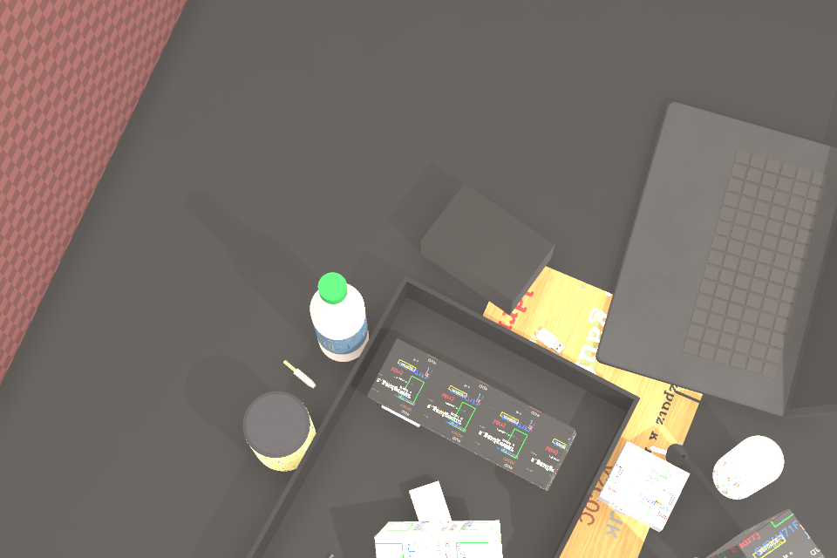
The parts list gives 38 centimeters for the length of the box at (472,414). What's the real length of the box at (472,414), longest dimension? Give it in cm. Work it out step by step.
True span ≈ 38.0 cm (from the question)
There's nothing to calculate: the length is 38.0 cm.
